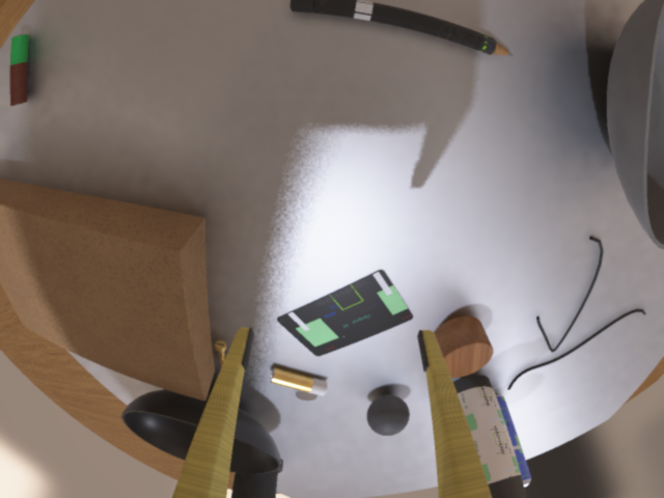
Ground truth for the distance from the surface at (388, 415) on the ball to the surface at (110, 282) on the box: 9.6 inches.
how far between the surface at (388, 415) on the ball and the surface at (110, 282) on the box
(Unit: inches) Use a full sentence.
Taking depth into account, the surface at (388, 415) on the ball and the surface at (110, 282) on the box are 9.6 inches apart.
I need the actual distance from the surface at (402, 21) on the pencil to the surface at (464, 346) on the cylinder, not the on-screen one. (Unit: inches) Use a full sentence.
As the crow flies, the surface at (402, 21) on the pencil to the surface at (464, 346) on the cylinder is 7.7 inches.
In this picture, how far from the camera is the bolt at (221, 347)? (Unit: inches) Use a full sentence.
The range from the camera to the bolt at (221, 347) is 8.4 inches.
